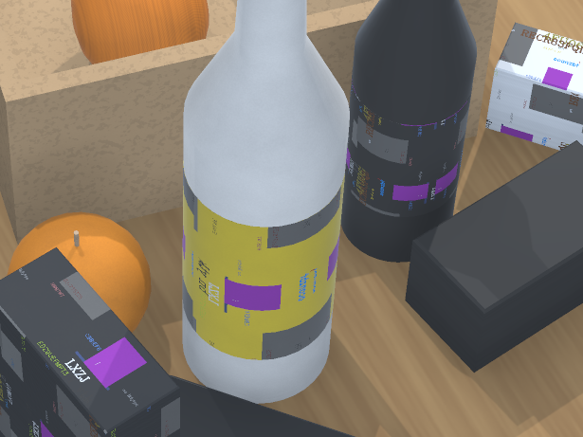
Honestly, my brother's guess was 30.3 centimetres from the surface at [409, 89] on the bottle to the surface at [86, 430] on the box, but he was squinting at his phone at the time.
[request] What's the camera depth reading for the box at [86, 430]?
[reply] 107.6 centimetres
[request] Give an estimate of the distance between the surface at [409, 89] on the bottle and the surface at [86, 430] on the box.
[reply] 25.2 centimetres
